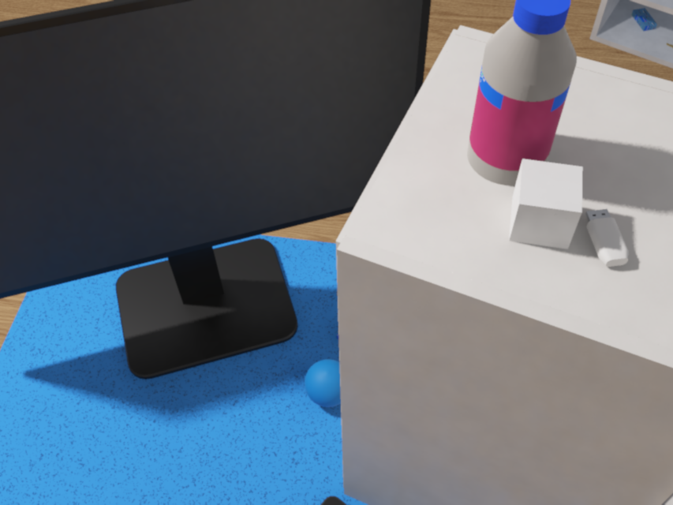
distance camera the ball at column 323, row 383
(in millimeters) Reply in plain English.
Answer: The range from the camera to the ball at column 323, row 383 is 898 millimetres.
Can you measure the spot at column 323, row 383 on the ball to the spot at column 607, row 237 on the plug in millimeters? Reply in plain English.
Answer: Measured in 3D, the distance from the spot at column 323, row 383 on the ball to the spot at column 607, row 237 on the plug is 484 millimetres.
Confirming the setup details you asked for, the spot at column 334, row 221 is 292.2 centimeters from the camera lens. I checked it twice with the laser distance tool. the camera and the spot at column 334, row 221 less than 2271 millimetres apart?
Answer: No.
